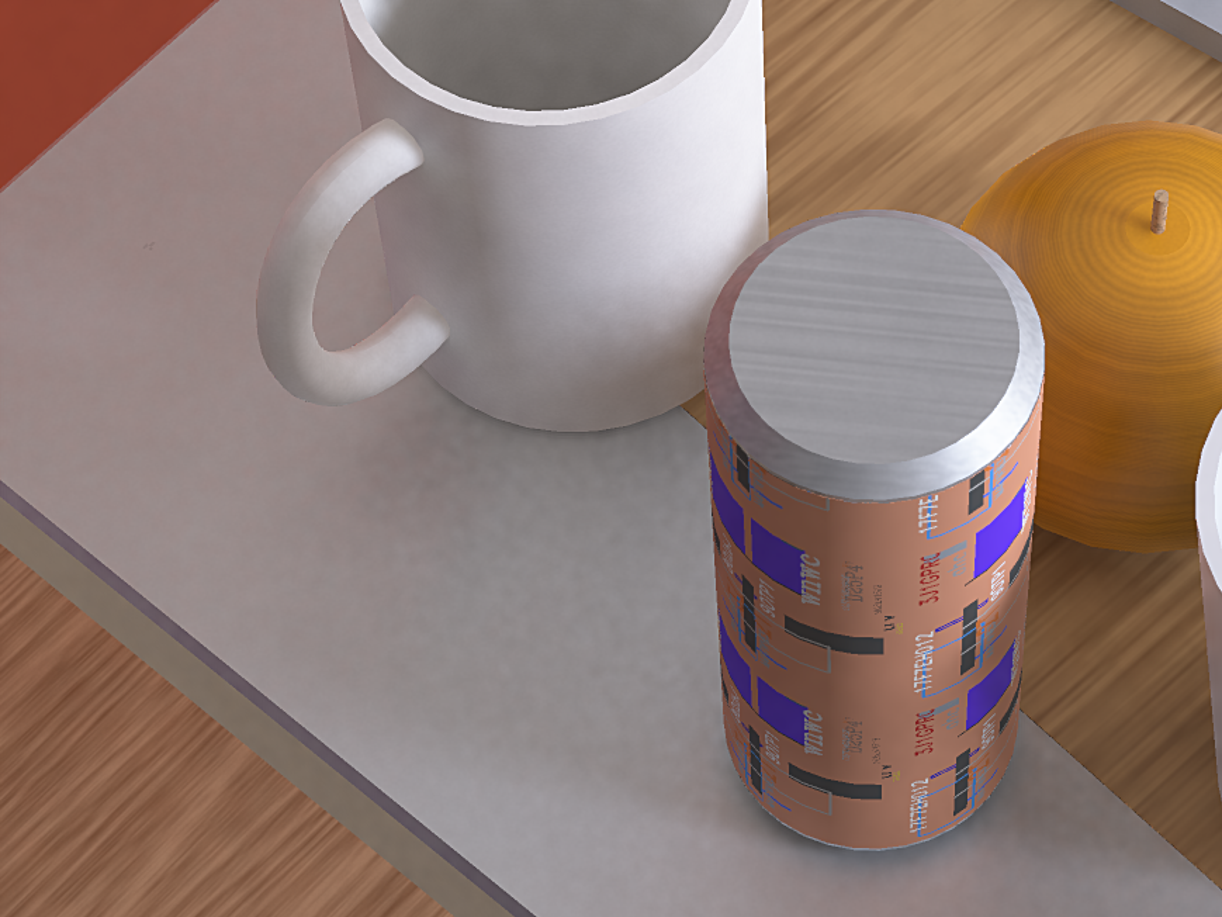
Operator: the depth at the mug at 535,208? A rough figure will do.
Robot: approx. 75cm
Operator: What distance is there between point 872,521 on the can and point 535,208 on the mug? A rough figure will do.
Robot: approx. 12cm
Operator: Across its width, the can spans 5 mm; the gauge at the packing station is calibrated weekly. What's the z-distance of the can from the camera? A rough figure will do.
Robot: approx. 67cm
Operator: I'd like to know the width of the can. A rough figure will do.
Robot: About 5cm, going by the photo. Is 5 mm a typo?
